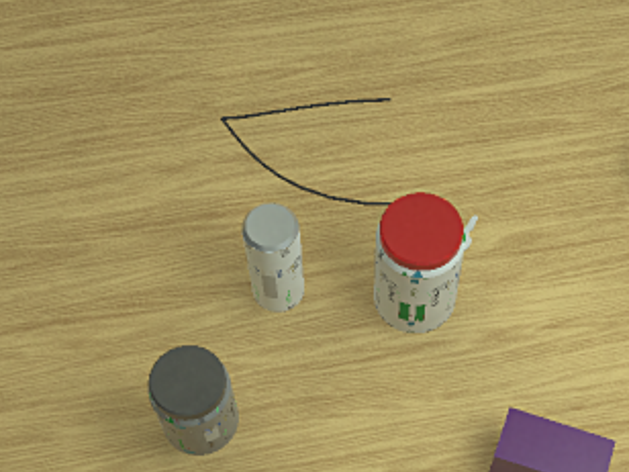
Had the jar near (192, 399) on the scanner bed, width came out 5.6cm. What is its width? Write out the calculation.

Real size = 5.6 cm (as stated)
There's nothing to calculate: the width is 5.6 cm.
